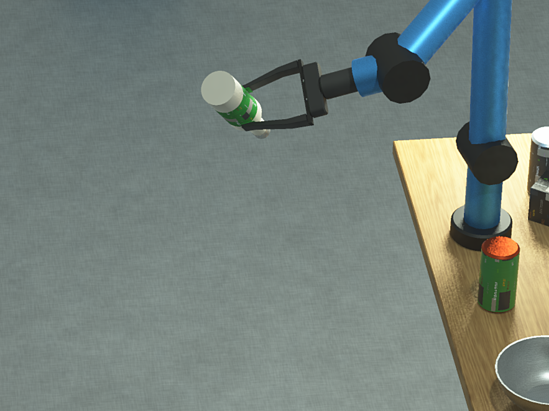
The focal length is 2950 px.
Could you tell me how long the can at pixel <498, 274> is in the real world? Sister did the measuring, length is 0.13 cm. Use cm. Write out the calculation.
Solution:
0.13 cm can't be right, so I'll go by the picture.
Depth: about 507.9 cm
Opposite edges: (495, 313), (501, 237)
Size in pixels = sqrt((501 - 495)^2 + (313 - 237)^2) = 76 px
Real size = depth * size in pixels / focal length = 507.9 * 76 / 2950 = 13.1 cm
